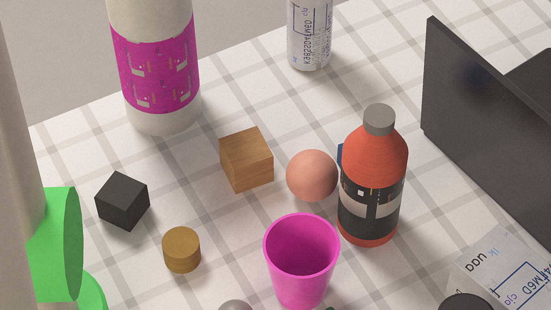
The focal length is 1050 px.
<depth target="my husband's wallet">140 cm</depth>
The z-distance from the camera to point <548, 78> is 122.9 cm.
